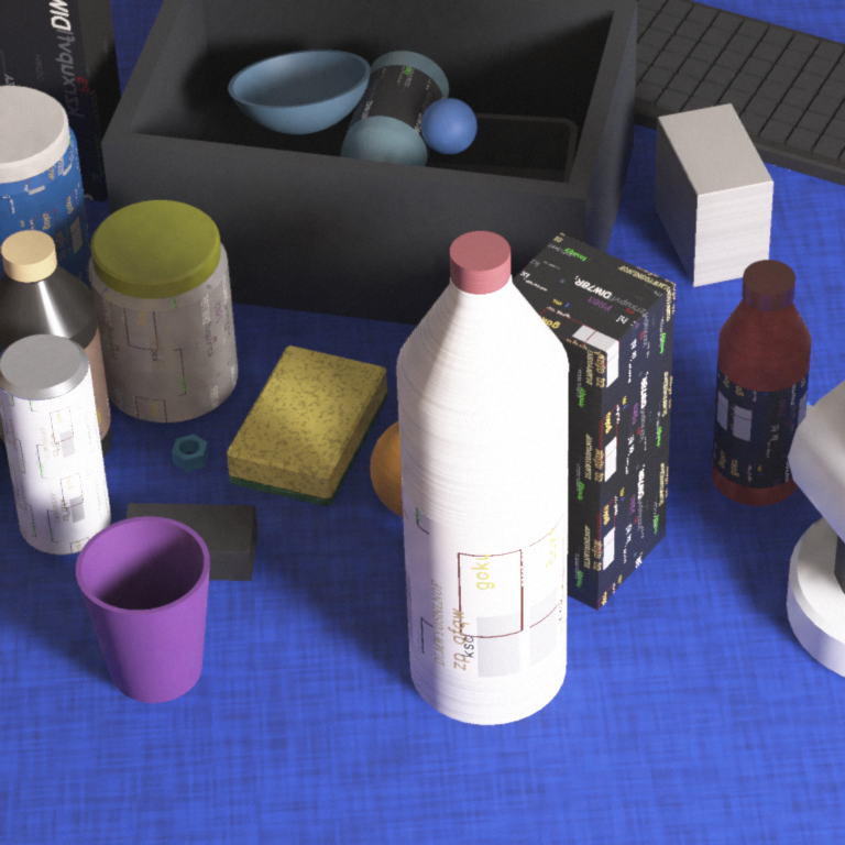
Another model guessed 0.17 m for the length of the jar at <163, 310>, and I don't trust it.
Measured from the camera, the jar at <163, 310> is 1.83 m away.
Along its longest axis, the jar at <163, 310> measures 0.13 m.
